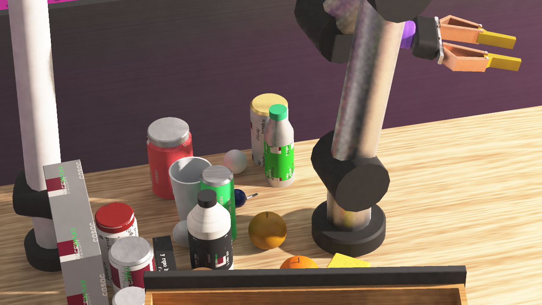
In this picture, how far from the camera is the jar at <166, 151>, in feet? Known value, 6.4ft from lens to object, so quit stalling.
6.4

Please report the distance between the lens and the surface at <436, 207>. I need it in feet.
6.5

